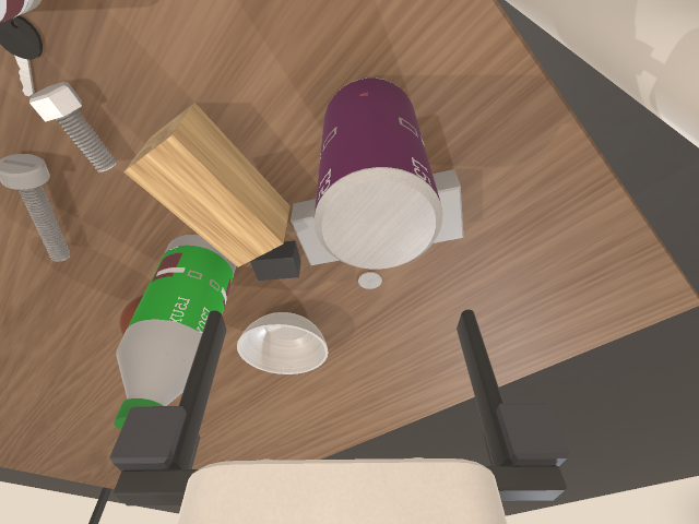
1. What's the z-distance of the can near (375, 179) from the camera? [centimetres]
17.7
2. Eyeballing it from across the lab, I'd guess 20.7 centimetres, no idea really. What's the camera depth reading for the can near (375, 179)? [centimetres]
17.7
